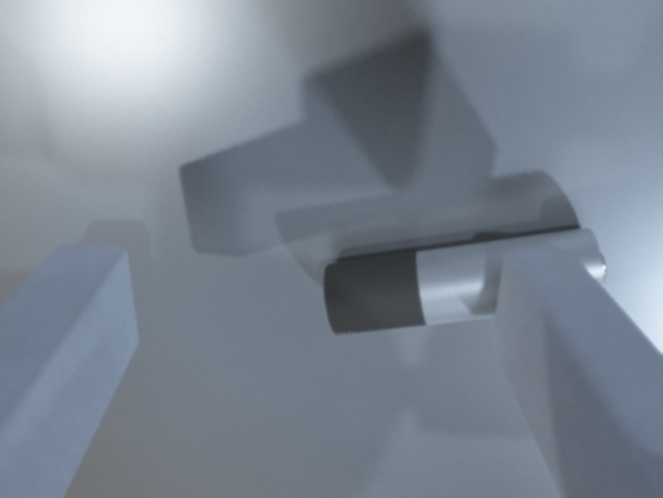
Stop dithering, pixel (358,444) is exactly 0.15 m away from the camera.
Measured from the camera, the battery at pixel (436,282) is 0.109 m away.
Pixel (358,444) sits 0.15 m from the camera.
